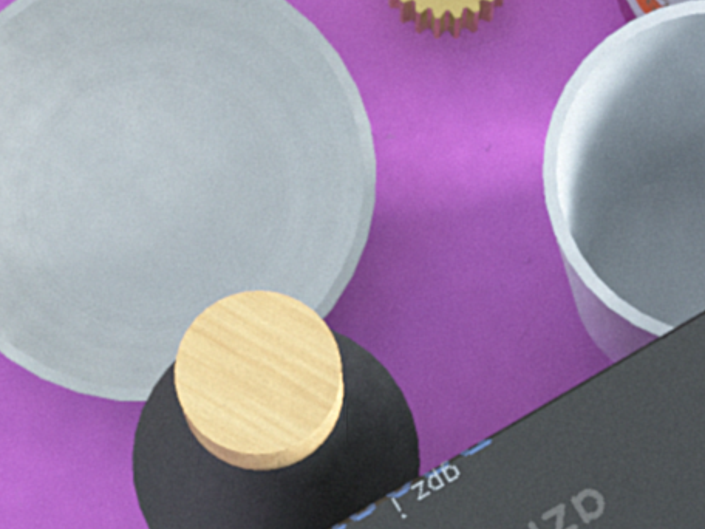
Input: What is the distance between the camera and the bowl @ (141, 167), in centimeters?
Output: ~84.5 cm
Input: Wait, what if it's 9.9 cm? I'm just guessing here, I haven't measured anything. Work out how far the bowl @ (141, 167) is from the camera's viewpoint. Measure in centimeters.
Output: ~84.5 cm
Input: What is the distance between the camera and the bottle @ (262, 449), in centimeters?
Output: ~59.8 cm
